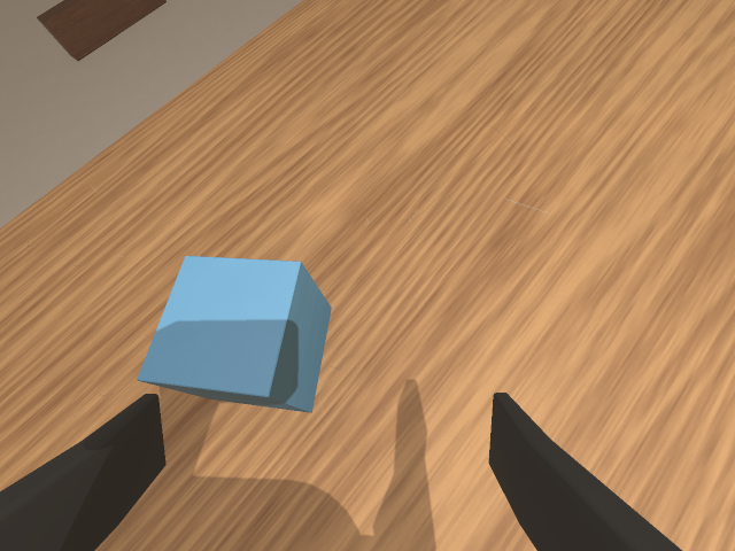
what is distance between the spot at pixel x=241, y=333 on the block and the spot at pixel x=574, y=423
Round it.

roughly 14 cm

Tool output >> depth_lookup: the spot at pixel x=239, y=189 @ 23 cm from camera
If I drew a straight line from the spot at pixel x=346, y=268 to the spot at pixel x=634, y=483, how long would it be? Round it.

I get 15 cm.

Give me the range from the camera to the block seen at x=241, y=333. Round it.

13 cm.

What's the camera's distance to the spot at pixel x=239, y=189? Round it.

You said it's 23 cm.

